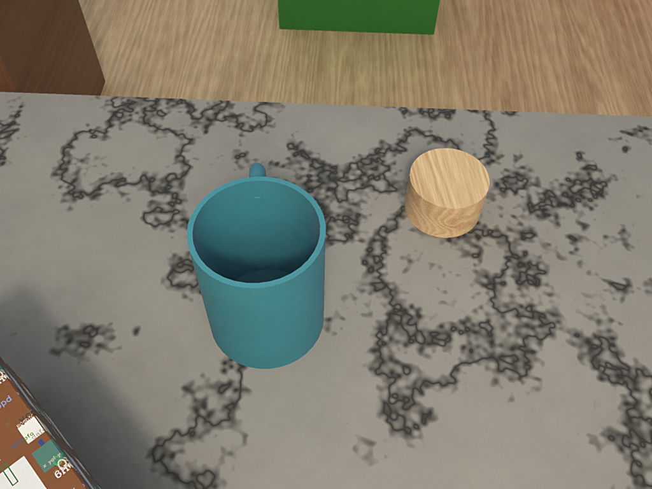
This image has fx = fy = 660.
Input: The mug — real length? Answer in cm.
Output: Around 11.9 centimetres
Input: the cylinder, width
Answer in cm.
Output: Around 5.4 centimetres
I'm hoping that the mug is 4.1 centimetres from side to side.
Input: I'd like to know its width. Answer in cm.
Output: Around 7 centimetres
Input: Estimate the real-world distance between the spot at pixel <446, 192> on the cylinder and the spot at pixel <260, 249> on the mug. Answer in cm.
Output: Around 13.3 centimetres
